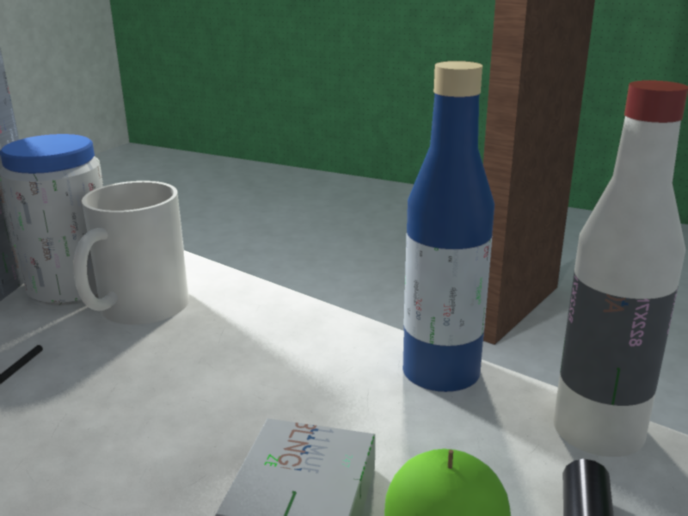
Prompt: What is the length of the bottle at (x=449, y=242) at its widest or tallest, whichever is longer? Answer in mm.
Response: 235

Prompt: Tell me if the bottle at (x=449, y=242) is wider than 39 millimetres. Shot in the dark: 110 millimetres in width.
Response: Yes.

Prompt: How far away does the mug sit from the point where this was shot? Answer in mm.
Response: 588

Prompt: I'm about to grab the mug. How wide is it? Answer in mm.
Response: 95

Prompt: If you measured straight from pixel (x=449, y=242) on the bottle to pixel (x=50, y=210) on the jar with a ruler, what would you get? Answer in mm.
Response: 351

